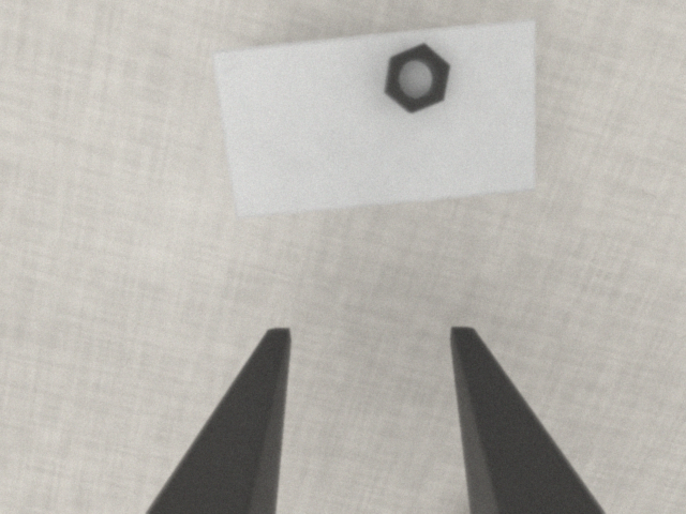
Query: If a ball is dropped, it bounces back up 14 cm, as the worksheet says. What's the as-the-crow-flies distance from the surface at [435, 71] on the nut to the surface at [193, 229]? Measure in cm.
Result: Approximately 9.4 cm
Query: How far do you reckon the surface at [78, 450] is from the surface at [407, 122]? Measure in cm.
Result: Approximately 16.3 cm
